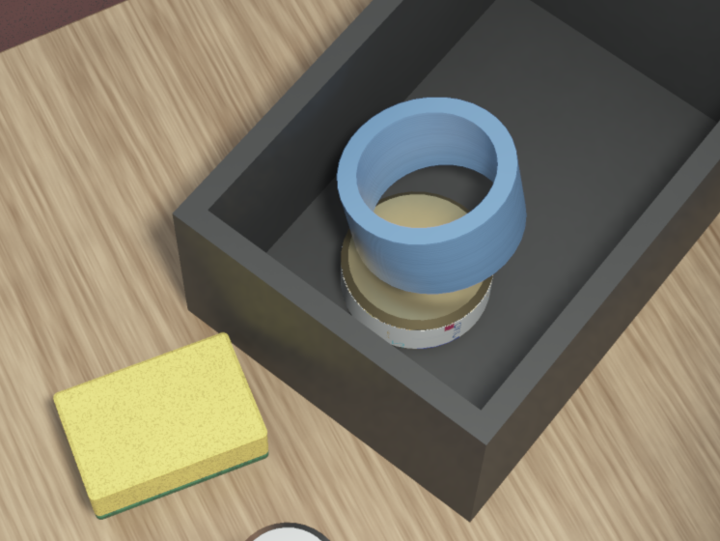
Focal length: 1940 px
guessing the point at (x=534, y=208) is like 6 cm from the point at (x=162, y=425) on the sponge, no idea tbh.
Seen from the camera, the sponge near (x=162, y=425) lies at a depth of 103 cm.
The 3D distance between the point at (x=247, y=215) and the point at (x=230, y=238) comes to 6 cm.
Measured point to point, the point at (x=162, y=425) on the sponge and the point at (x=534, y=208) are 26 cm apart.
